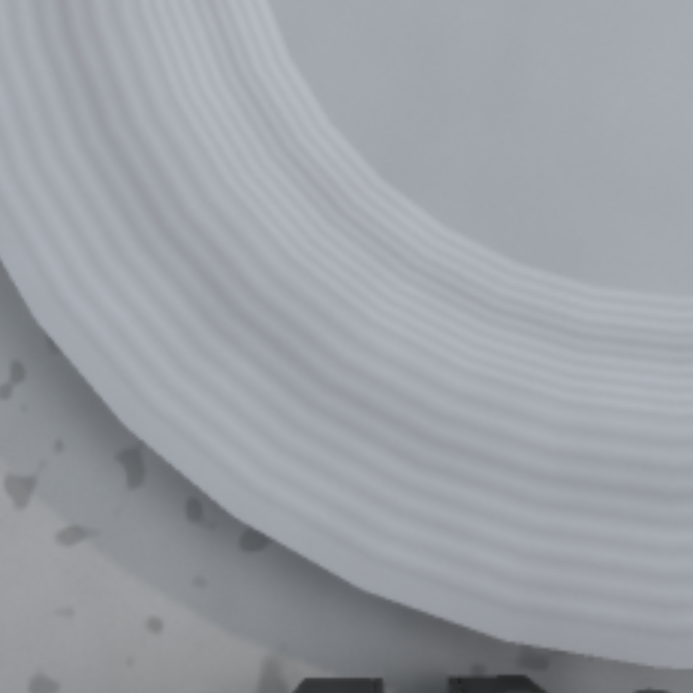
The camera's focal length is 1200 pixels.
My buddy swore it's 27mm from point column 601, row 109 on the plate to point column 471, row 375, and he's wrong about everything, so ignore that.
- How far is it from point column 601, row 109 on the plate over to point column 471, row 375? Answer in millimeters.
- 38mm
